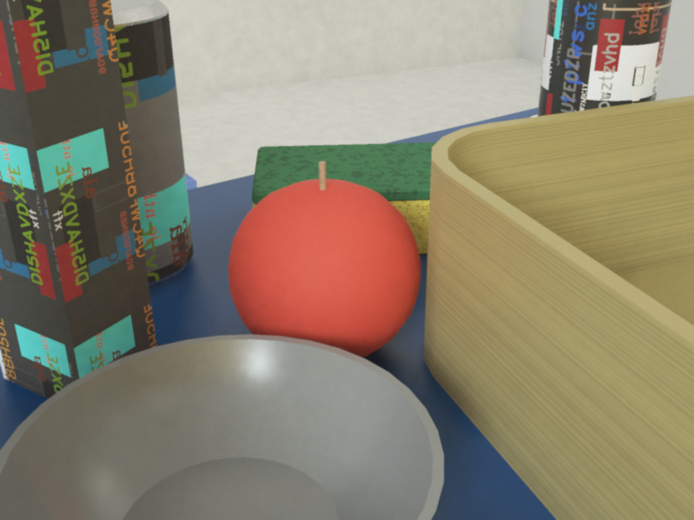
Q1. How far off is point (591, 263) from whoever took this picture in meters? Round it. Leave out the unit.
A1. 0.21

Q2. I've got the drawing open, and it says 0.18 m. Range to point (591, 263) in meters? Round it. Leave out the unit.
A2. 0.18

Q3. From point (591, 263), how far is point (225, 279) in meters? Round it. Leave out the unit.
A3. 0.18

